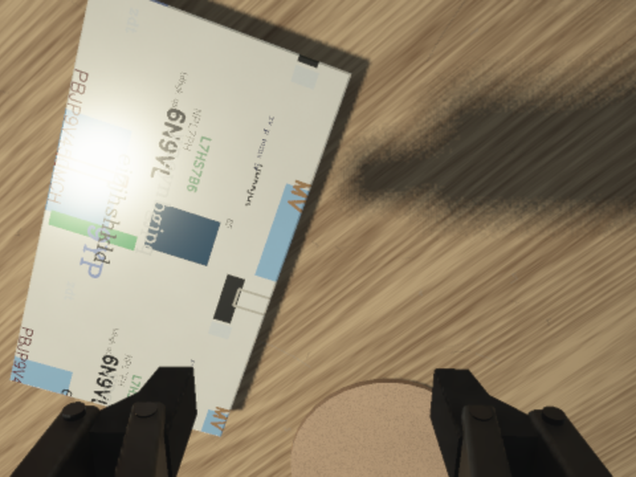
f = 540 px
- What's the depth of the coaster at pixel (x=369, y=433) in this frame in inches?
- ~11.6 in
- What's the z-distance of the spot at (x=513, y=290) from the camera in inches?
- ~10.8 in
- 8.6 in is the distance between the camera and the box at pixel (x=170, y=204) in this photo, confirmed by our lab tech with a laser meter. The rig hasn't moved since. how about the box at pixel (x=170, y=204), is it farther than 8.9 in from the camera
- nope
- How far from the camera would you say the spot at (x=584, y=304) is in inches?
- ~10.4 in
